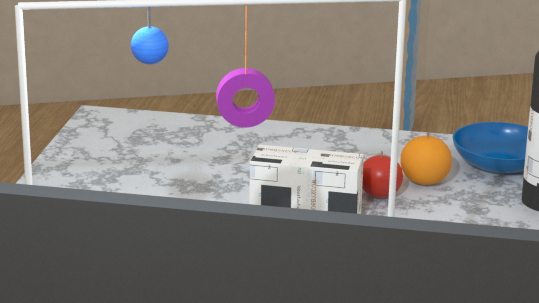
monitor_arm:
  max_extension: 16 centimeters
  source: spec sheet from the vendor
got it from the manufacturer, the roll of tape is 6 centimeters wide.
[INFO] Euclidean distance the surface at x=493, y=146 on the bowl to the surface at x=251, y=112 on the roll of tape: 72 centimeters.
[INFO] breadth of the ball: 4 centimeters.
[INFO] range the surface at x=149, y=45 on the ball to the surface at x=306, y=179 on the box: 46 centimeters.
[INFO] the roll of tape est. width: 6 centimeters.
